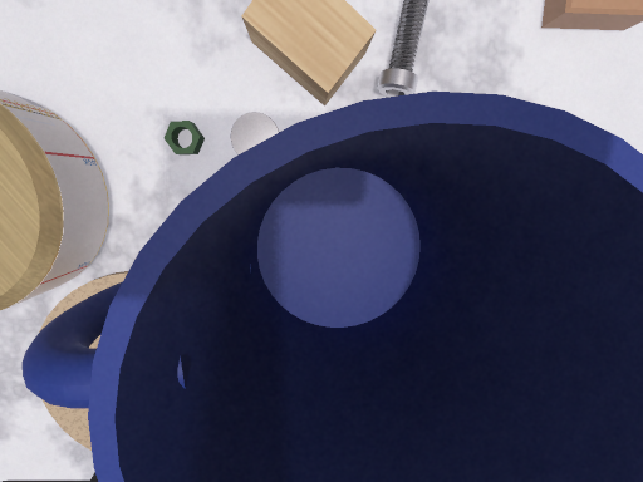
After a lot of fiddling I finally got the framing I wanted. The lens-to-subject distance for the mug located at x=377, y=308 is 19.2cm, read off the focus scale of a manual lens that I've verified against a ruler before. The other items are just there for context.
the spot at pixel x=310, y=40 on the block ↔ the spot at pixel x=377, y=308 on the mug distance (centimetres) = 14.7
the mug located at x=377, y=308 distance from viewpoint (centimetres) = 19.2
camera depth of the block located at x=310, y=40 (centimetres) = 14.3
